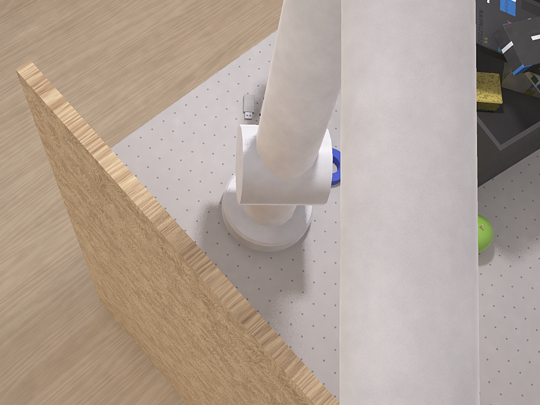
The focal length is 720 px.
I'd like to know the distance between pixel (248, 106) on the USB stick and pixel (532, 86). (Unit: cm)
It's about 49.5 centimeters.

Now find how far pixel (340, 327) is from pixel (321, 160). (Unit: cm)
They're about 51.5 centimeters apart.

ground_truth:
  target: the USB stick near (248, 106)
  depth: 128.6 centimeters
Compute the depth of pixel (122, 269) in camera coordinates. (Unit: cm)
125.6 centimeters from the camera.

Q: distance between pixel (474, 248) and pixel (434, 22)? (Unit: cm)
It comes to 14.4 centimeters.

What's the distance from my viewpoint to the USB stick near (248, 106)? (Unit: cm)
Based on your figure, 128.6 centimeters.

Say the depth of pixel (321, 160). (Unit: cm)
100.7 centimeters.

